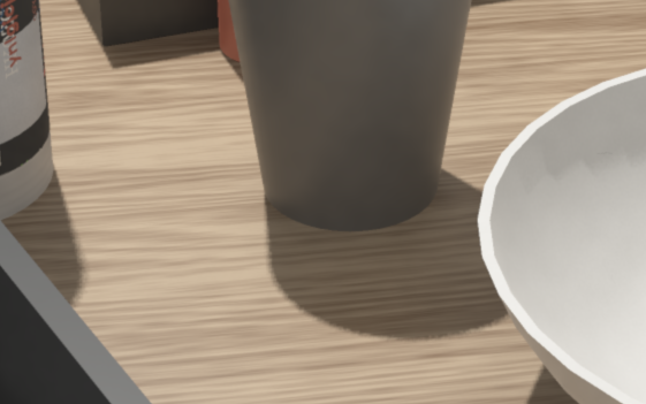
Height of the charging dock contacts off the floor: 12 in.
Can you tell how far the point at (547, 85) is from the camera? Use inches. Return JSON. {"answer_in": 27.7}
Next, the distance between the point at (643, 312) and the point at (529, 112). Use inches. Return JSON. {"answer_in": 4.8}
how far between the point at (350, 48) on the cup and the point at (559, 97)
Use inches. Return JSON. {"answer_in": 5.1}
